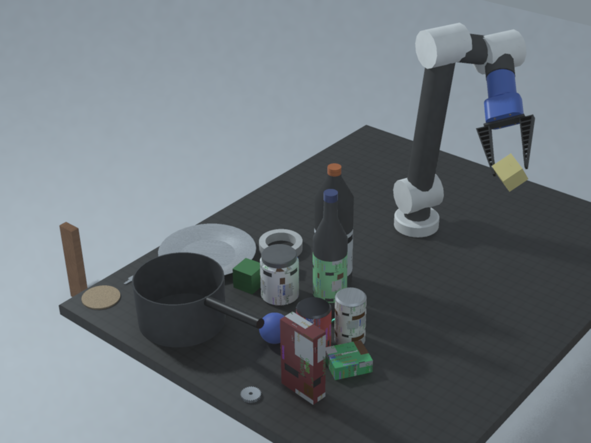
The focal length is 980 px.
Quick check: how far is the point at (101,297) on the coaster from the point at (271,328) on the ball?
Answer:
1.4 feet
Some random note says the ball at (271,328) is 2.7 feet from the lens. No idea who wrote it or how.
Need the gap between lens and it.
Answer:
6.8 feet
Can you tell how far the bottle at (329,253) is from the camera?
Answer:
6.9 feet
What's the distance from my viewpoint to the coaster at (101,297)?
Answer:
7.4 feet
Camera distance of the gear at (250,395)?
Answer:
6.5 feet
